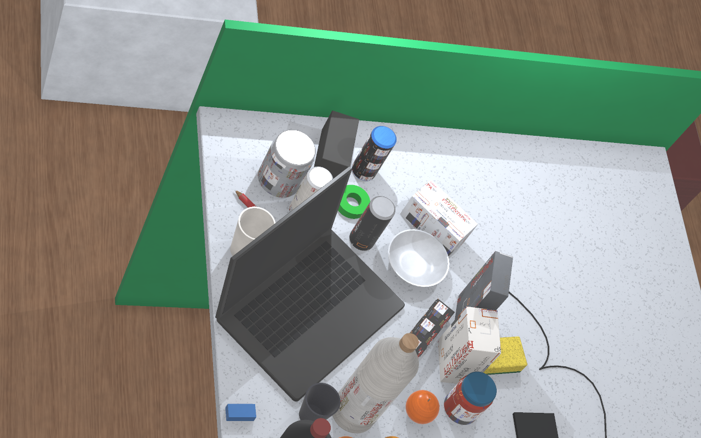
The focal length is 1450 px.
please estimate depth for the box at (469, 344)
Approx. 2.69 meters.

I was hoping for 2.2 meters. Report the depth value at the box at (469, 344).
Approx. 2.69 meters.

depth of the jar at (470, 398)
Approx. 2.69 meters.

